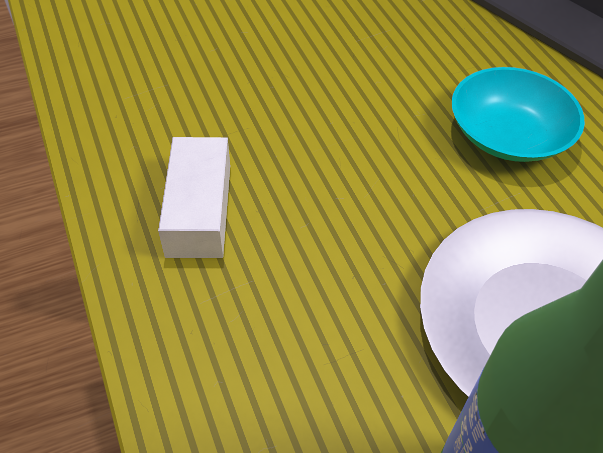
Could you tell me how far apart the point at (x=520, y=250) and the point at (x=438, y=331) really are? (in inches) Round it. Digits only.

3

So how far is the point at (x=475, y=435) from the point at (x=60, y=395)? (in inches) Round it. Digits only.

43

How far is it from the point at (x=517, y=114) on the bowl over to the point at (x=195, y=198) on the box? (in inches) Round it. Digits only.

10

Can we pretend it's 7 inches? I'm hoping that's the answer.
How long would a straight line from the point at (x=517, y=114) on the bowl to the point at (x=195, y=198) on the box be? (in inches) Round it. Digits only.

10

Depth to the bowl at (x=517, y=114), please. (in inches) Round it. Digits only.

20

